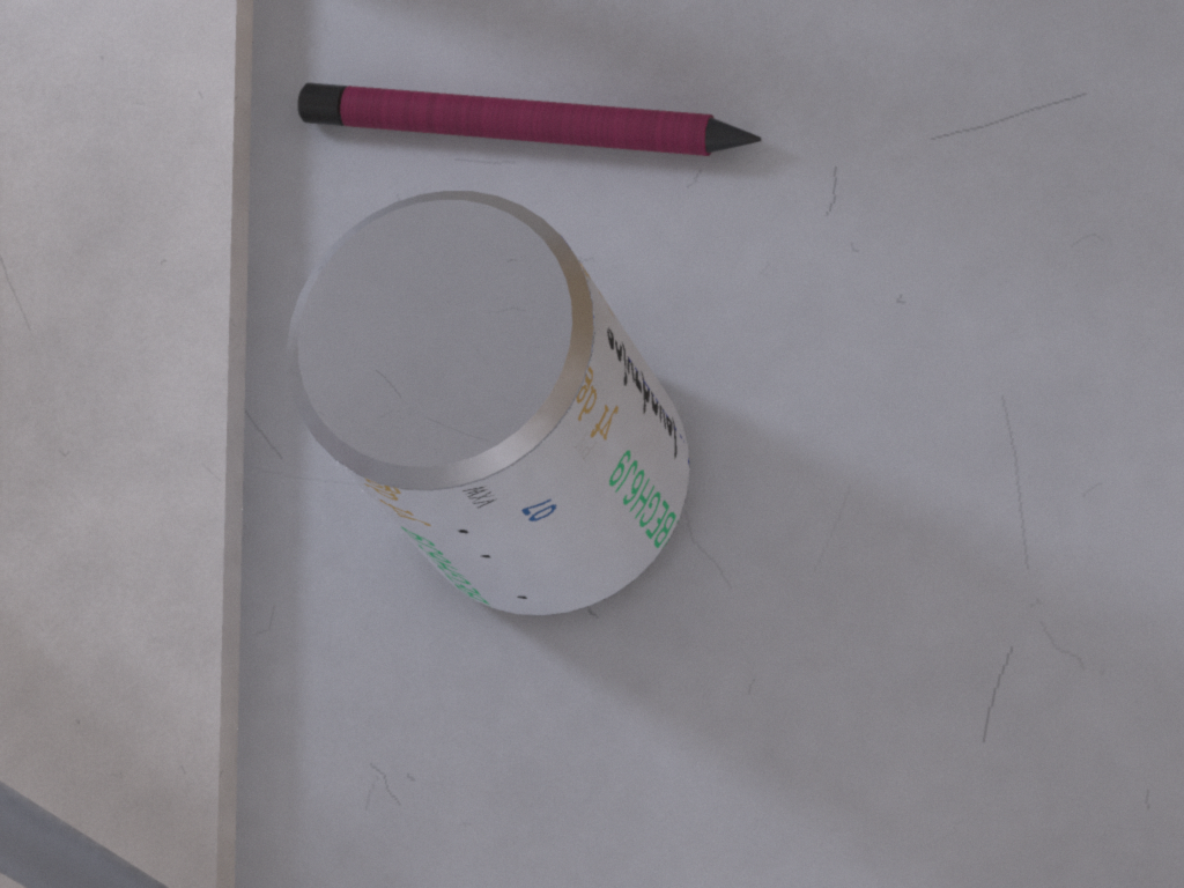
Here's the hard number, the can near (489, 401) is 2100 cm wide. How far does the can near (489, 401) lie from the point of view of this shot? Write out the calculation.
2100 cm can't be right, so I'll go by the picture.
Actual size ≈ 7.3 cm
Endpoints: (380, 509), (604, 298)
Size in the image = √((604 - 380)² + (509 - 298)²) = 308 px
Focal length ≈ 3760 px
Depth = focal length × actual size / size in the image = 3760 × 7.3 / 308 = 89.1 cm
